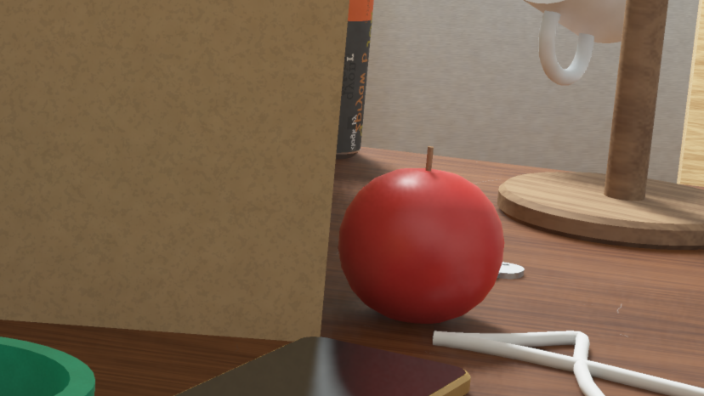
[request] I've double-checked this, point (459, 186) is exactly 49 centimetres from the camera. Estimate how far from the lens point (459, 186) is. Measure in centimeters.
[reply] 49 centimetres
